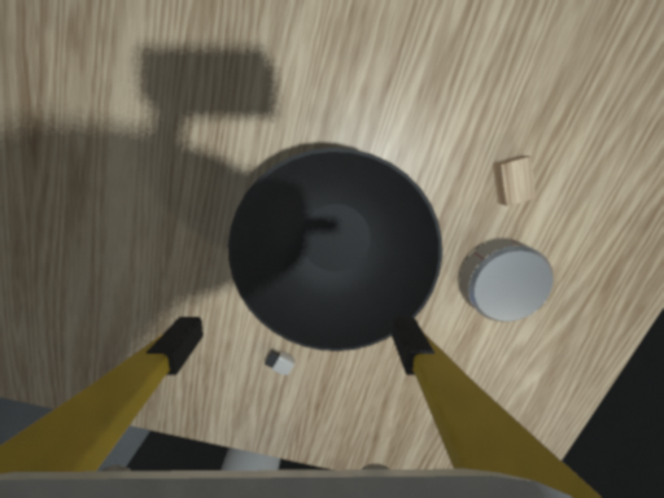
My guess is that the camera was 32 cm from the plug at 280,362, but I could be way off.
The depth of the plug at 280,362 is 37 cm.
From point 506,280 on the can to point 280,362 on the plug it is 26 cm.
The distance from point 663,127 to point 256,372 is 51 cm.
